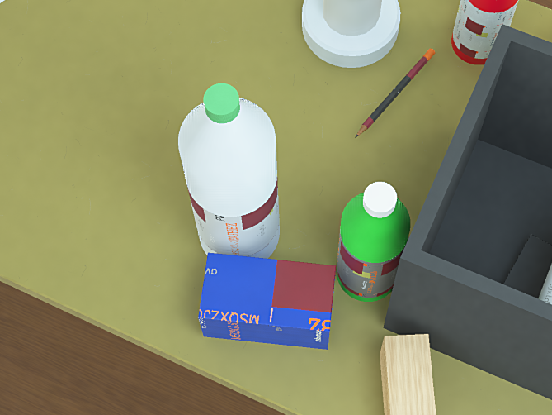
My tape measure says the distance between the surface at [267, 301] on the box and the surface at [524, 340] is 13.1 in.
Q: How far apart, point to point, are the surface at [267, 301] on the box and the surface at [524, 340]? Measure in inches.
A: 13.1 in.
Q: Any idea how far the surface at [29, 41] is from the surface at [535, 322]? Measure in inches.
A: 35.1 in.
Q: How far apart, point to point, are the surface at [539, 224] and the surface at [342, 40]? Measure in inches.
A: 15.4 in.
